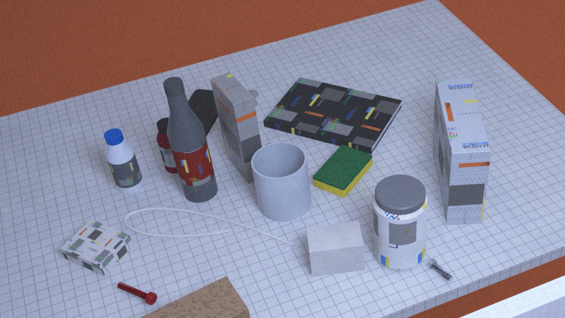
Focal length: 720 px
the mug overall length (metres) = 0.132
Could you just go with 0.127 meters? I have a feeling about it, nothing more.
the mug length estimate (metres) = 0.132
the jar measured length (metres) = 0.148
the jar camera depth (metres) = 1.034
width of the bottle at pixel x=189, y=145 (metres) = 0.058
